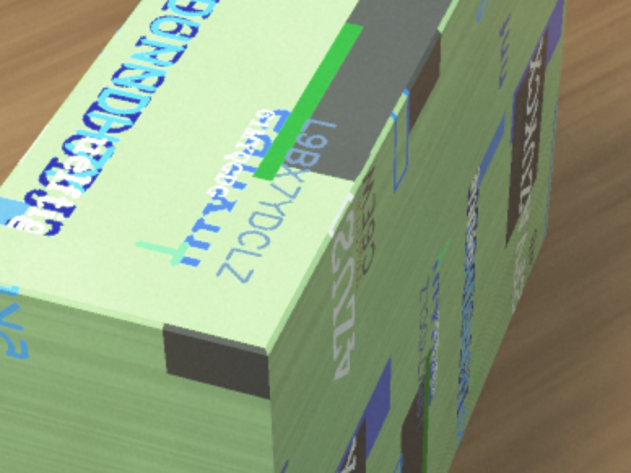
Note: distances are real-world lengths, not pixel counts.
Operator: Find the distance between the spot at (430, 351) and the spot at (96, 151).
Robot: Roughly 11.1 cm
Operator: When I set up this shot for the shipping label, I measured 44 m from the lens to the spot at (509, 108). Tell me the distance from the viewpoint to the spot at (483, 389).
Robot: Roughly 49.1 cm
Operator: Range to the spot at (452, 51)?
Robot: Roughly 37.1 cm
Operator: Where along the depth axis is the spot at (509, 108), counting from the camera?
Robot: It looks closer to 44 cm, so I'd double-check that 44 m.
